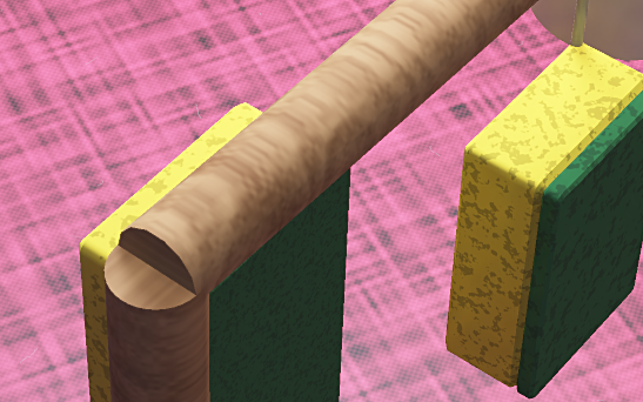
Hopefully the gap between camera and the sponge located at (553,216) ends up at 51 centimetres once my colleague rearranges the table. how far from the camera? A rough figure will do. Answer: 66 centimetres.
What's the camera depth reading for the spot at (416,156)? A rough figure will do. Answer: 112 centimetres.
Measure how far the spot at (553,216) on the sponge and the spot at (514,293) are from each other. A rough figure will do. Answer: 4 centimetres.
